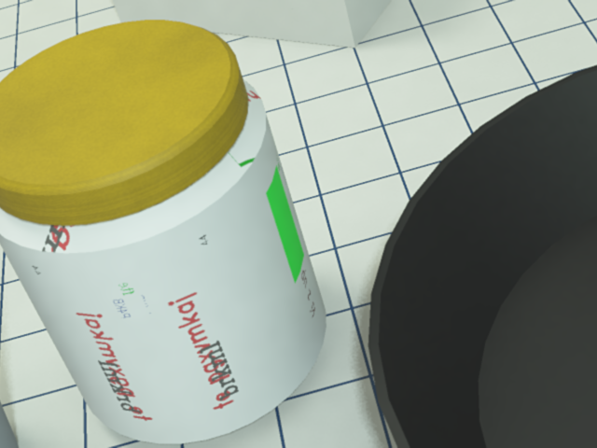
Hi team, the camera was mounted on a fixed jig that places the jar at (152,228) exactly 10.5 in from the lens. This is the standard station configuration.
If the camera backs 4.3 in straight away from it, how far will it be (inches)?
Going by the figure you gave, it's 14.8 in.
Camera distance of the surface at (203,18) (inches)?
It's 18.6 in away.
